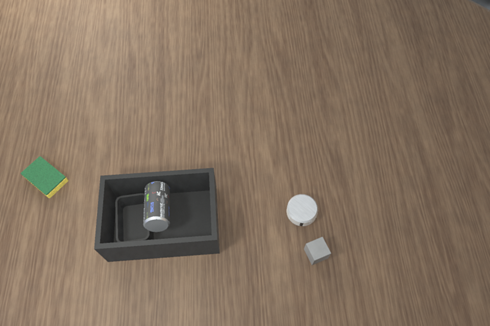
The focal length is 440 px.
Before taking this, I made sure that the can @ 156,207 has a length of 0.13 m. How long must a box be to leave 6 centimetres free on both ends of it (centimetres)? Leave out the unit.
25
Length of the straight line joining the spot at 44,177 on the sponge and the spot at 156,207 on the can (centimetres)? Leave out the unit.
38.8
